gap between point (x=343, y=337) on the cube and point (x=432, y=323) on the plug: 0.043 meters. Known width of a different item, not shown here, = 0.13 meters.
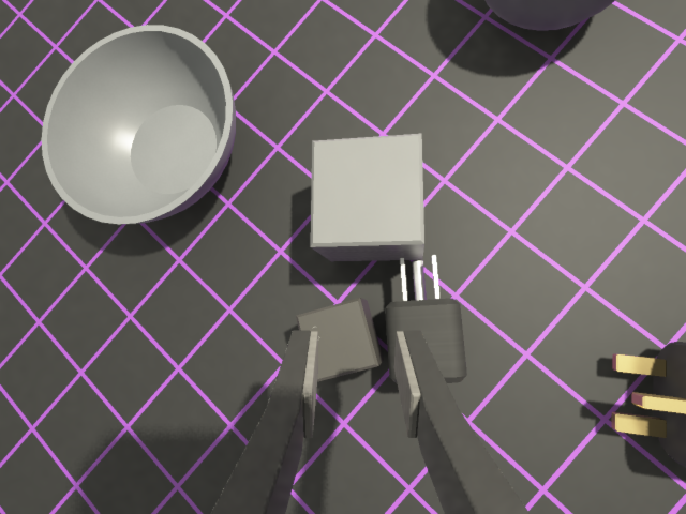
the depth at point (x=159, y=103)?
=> 0.269 meters.
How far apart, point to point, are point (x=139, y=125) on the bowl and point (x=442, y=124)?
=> 0.194 meters.
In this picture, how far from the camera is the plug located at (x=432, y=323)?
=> 0.195 meters.
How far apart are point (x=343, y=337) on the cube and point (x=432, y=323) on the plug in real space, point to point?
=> 0.043 meters.
